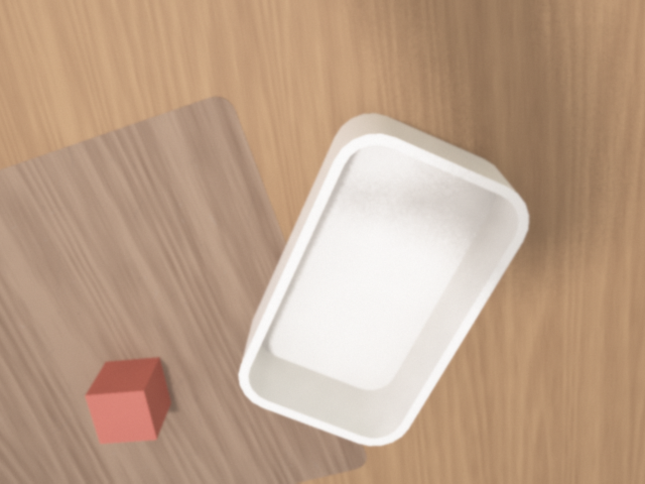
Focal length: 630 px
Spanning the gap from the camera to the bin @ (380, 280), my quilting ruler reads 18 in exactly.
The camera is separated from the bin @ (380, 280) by 18 in.
